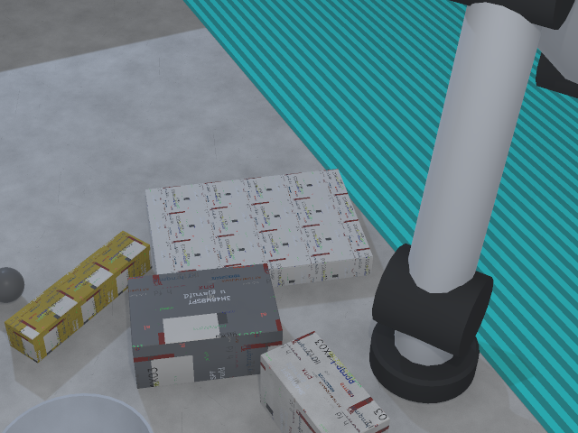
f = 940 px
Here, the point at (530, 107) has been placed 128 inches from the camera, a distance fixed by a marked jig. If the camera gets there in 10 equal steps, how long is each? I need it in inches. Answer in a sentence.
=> That comes to 12.8 inches.
